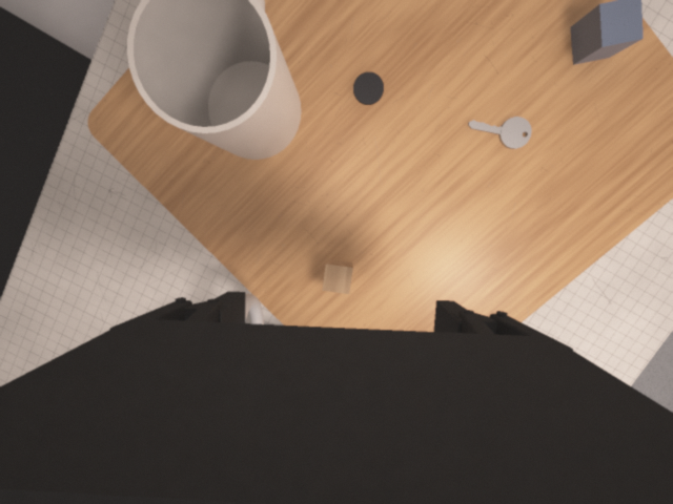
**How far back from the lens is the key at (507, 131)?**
23.2 cm

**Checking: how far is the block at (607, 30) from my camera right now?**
20 cm

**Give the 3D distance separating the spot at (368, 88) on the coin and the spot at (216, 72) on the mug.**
11.1 cm

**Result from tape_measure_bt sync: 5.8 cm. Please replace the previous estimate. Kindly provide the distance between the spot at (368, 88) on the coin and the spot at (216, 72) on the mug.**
5.8 cm

